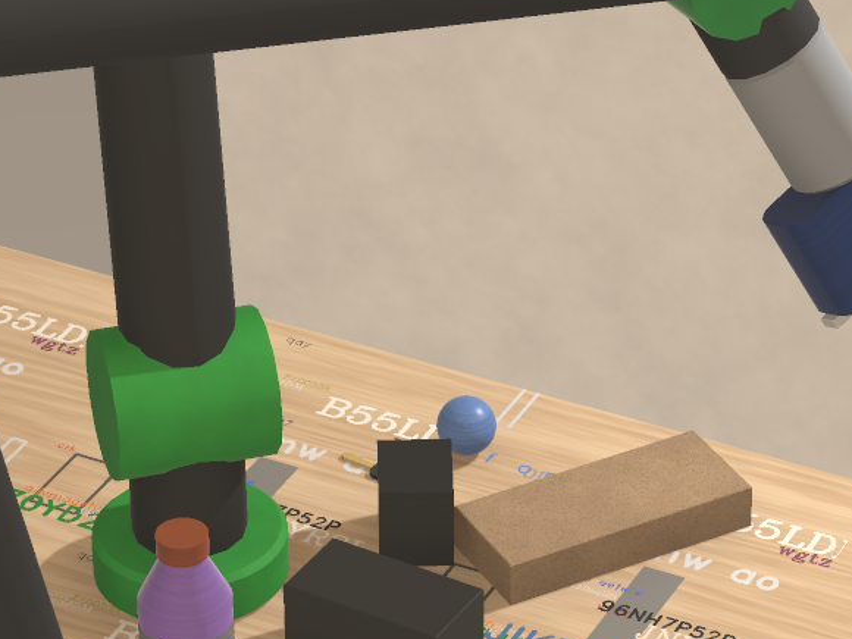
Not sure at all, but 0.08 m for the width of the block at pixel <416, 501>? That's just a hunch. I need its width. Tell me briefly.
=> About 0.05 m across.
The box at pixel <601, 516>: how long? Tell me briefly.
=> It's about 0.18 m long.
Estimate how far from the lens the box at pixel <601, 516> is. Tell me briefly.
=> I'd say 2.81 m.
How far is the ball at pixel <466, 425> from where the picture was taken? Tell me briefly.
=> Approximately 2.89 m.
